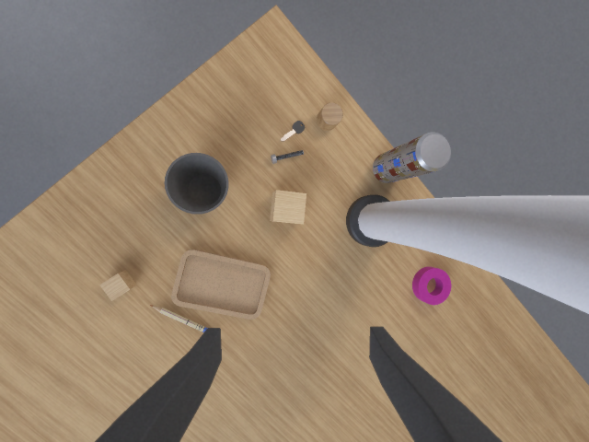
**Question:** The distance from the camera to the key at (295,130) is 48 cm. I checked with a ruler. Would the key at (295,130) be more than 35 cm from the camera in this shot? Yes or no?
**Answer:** yes

